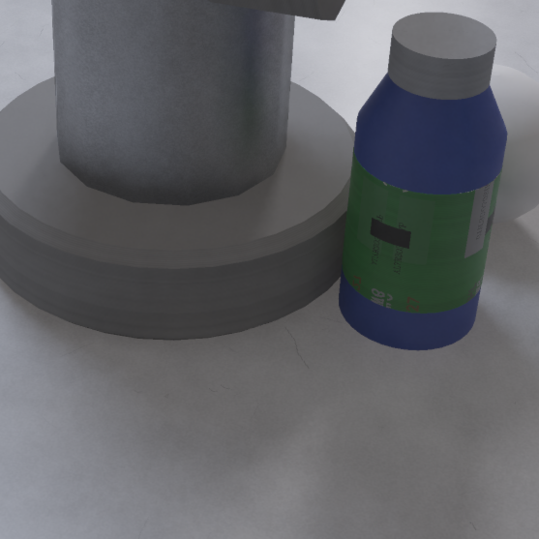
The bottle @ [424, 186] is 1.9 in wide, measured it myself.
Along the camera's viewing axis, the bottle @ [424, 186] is 16.2 in out.
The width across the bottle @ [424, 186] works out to 1.9 in.
